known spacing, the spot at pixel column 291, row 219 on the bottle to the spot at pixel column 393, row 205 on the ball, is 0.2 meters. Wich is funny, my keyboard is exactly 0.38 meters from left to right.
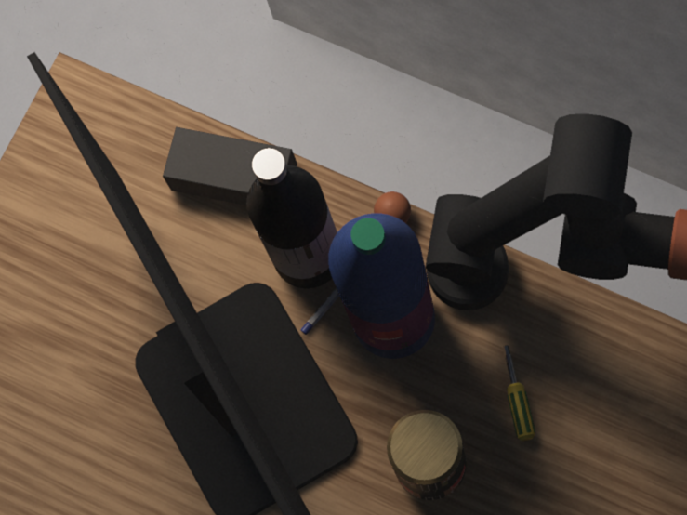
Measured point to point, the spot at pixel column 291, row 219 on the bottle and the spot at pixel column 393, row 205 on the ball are 0.2 meters apart.
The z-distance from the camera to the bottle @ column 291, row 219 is 1.73 meters.
